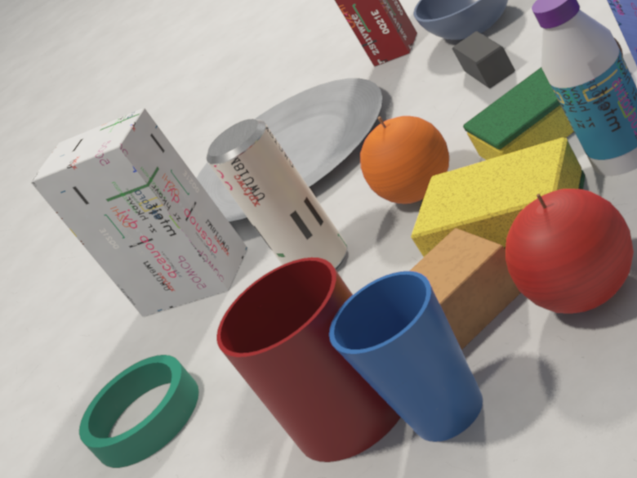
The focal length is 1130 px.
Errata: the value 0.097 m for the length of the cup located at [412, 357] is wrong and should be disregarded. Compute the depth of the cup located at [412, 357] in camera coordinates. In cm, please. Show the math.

Actual span ~ 10.4 cm
Endpoints: (359, 290), (478, 414)
Span in pixels = sqrt((478 - 359)**2 + (414 - 290)**2) = 172 px
Distance = focal length * actual span / span in pixels = 1130 * 10.4 / 172 = 68.3 cm
